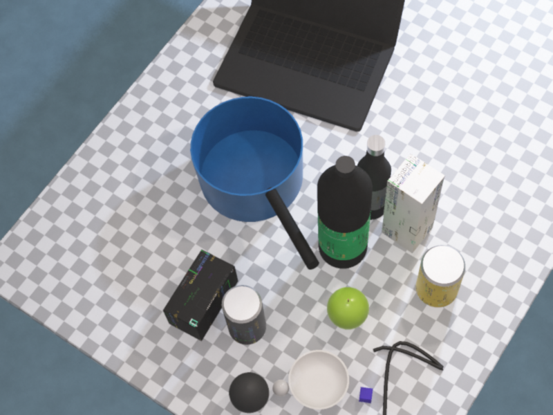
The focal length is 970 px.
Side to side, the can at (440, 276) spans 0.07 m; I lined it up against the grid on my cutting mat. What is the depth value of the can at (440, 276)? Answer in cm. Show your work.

Physical span = 7.0 cm (as stated)
Edges: (419, 269), (460, 283)
Apparent span = √((460 − 419)² + (283 − 269)²) = 43 px
Depth = focal length × physical span / apparent span = 970 × 7.0 / 43 = 157.9 cm
